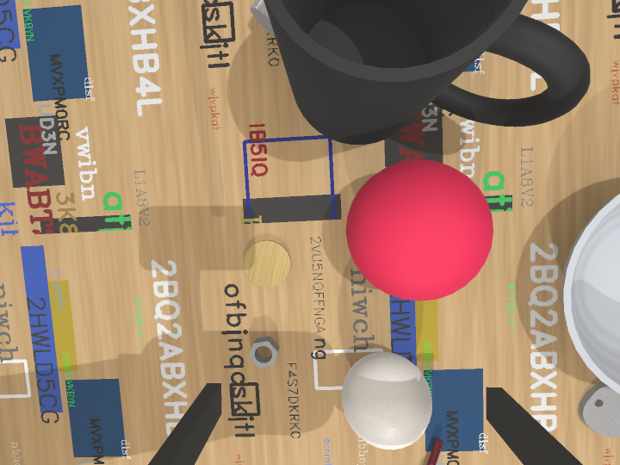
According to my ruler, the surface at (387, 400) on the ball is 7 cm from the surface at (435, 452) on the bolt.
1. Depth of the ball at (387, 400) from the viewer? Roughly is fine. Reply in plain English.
Depth: 16 cm.
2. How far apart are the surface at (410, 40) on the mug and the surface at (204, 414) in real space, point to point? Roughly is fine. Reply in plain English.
It comes to 19 cm.
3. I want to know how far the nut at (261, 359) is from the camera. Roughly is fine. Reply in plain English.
20 cm.
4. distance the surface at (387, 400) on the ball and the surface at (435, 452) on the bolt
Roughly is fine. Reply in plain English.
7 cm
